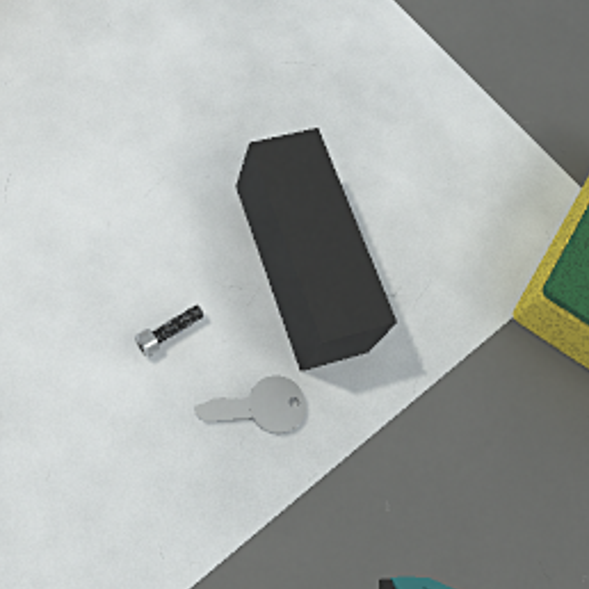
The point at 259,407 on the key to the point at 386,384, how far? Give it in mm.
roughly 50 millimeters
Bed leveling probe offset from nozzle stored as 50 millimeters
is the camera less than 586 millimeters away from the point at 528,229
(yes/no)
yes
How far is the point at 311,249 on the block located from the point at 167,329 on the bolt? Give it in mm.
roughly 61 millimeters
